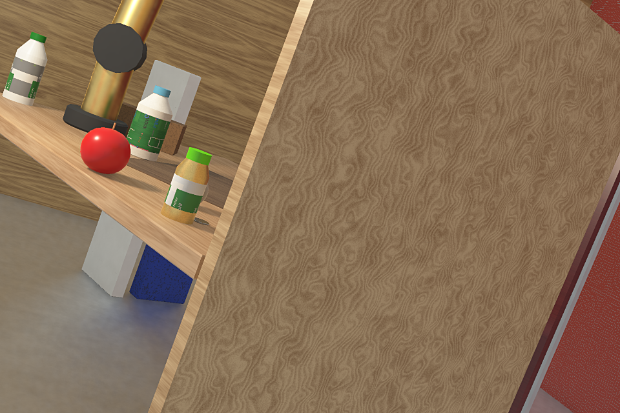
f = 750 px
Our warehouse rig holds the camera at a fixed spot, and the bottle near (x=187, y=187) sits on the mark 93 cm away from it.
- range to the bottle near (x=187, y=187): 93 cm.
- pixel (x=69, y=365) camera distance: 220 cm.
